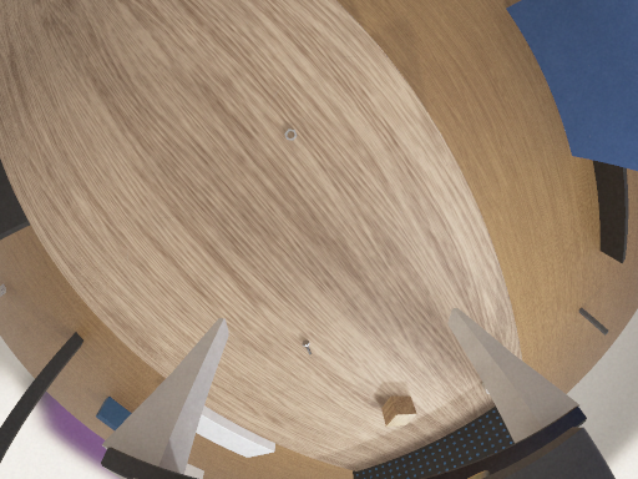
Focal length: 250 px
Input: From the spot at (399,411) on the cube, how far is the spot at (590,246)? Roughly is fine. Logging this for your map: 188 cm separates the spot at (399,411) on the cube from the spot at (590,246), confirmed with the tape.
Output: In the real scene, the spot at (399,411) on the cube and the spot at (590,246) are separated by 188 cm, point to point.
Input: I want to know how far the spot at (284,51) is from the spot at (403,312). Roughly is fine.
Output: The segment joining the spot at (284,51) and the spot at (403,312) has a length of 30 cm.
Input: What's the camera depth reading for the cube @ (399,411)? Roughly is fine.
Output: The cube @ (399,411) has a depth from the camera of 31 cm.
